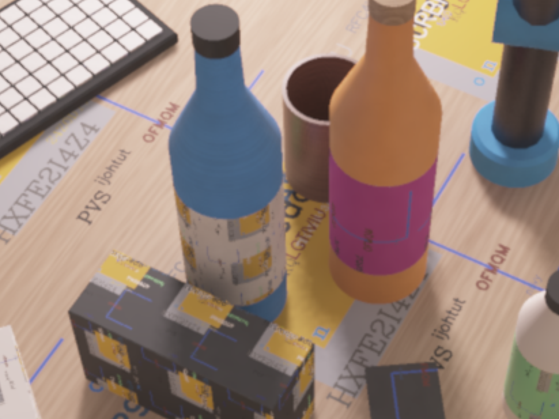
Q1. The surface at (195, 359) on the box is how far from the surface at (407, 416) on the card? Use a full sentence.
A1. Measured point to point, the surface at (407, 416) on the card and the surface at (195, 359) on the box are 175 millimeters apart.

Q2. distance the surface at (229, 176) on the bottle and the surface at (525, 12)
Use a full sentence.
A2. The straight-line distance between the surface at (229, 176) on the bottle and the surface at (525, 12) is 248 millimeters.

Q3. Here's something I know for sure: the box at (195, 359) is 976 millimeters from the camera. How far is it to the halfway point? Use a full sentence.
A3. That comes to 488 millimeters.

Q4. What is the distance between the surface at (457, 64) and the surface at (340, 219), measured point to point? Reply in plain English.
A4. Straight-line distance, the surface at (457, 64) to the surface at (340, 219): 267 millimeters.

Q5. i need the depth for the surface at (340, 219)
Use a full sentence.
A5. The distance from the camera to the surface at (340, 219) is 1046 millimeters.

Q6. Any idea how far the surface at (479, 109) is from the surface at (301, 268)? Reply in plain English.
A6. Straight-line distance, the surface at (479, 109) to the surface at (301, 268): 218 millimeters.

